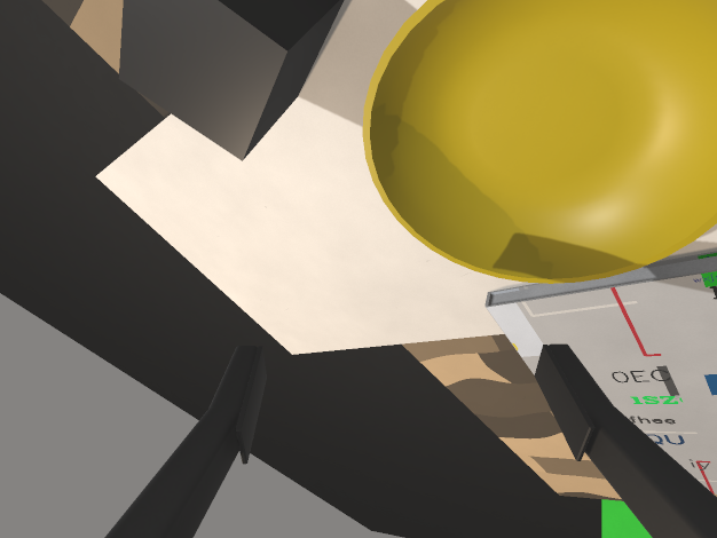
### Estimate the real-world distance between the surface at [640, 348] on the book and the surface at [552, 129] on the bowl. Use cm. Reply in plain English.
The straight-line distance between the surface at [640, 348] on the book and the surface at [552, 129] on the bowl is 13.4 centimetres.

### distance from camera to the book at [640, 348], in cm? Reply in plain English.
The distance from the camera to the book at [640, 348] is 23.2 centimetres.

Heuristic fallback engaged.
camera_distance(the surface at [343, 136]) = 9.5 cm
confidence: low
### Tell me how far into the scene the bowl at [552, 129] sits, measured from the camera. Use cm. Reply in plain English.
In camera coordinates, the bowl at [552, 129] has a depth of 17.2 centimetres.

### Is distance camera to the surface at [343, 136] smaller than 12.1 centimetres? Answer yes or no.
No.

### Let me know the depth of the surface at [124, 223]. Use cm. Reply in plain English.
Seen from the camera, the surface at [124, 223] lies at a depth of 217.8 centimetres.

